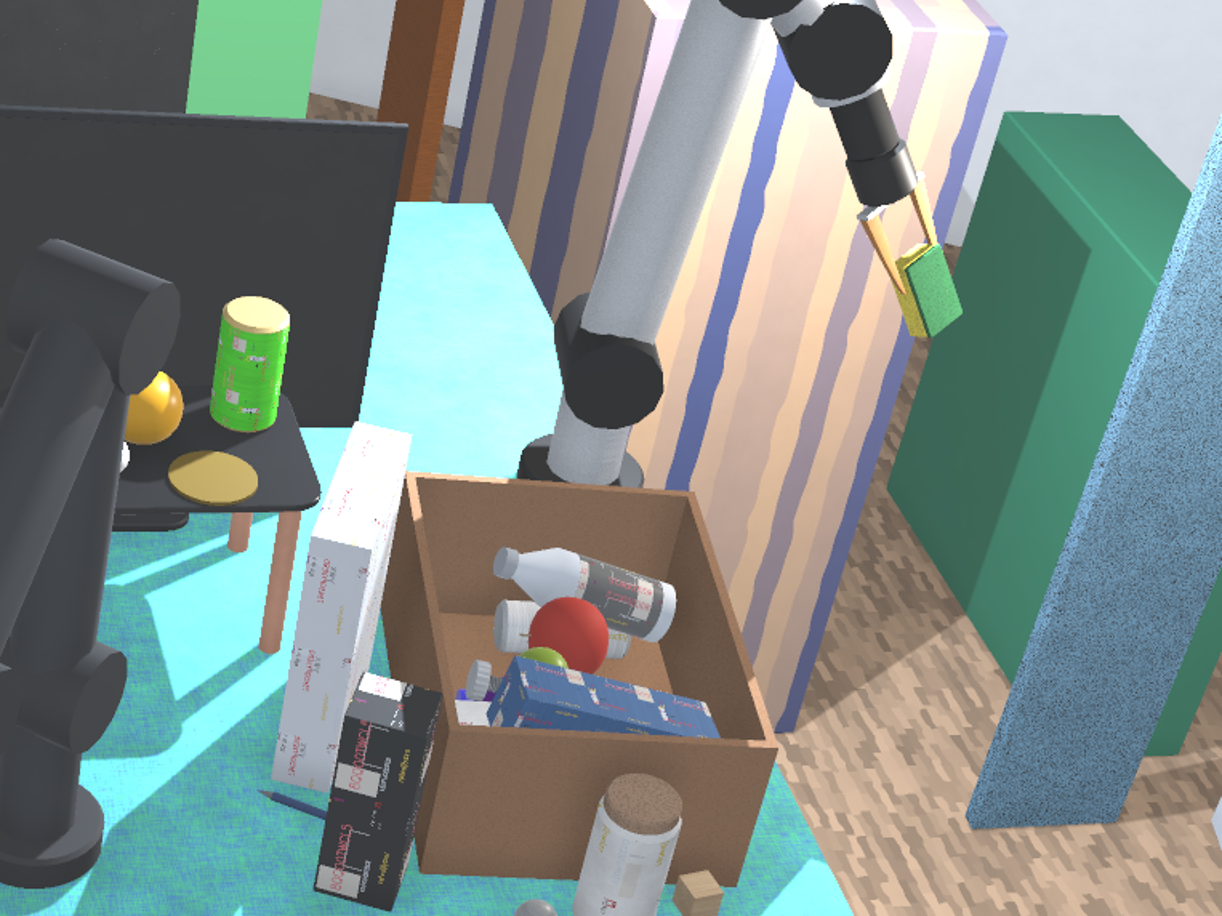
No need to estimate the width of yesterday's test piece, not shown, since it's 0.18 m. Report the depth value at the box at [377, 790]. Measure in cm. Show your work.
Real span ≈ 7.7 cm
Edge pixels: (334, 783), (420, 801)
Apparent span = √((420 − 334)² + (801 − 783)²) = 88 px
Focal length ≈ 2580 px
Distance = focal length × real span ÷ apparent span = 2580 × 7.7 ÷ 88 = 225.8 cm
